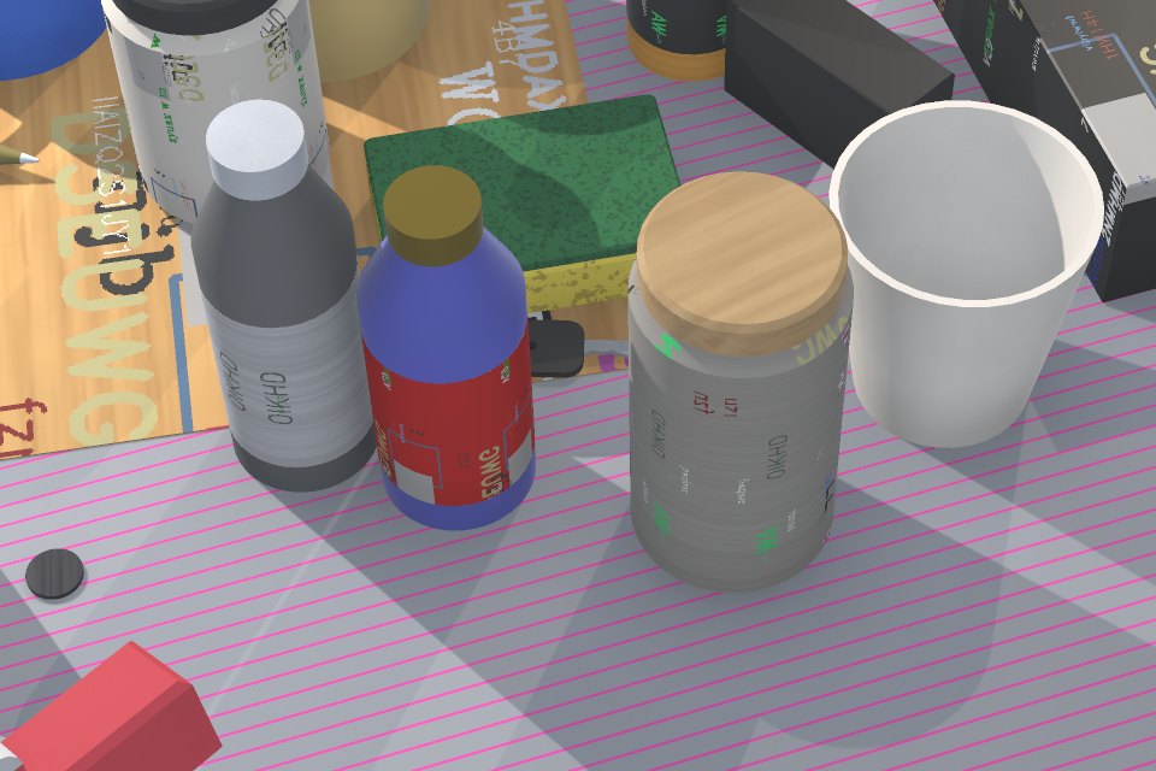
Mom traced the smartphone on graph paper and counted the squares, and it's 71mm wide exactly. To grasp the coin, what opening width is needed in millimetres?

19mm

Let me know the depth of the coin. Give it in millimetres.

907mm

